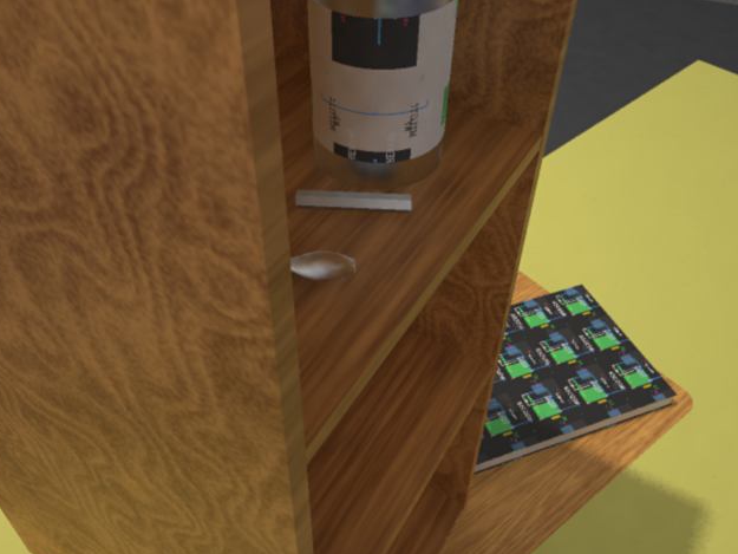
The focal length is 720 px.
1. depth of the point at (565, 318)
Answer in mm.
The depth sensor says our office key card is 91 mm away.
777
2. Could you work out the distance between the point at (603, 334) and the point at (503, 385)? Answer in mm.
131
